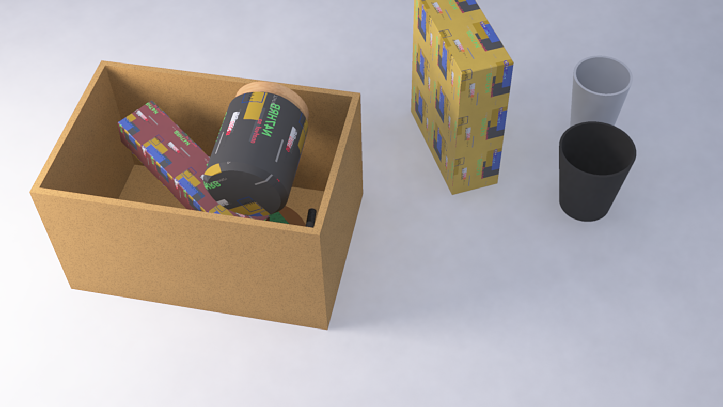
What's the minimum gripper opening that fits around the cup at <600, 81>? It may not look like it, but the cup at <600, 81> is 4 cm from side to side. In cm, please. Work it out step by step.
Real span = 4.0 cm (given)
Answer: 4.0 cm
